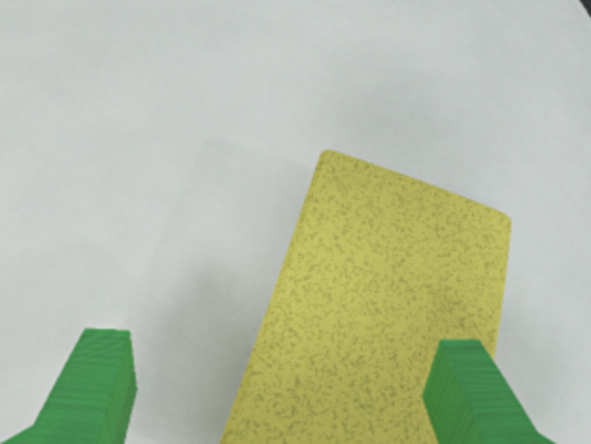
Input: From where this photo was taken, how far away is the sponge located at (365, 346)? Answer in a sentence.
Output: It's 13 cm away.
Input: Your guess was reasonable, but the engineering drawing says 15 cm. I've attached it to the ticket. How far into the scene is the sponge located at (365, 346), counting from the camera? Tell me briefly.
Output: Using the given value, 15 cm.
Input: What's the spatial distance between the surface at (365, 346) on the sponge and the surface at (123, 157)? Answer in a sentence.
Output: I get 12.4 cm.
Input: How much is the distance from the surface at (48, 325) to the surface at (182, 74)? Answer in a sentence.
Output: It comes to 12.7 cm.
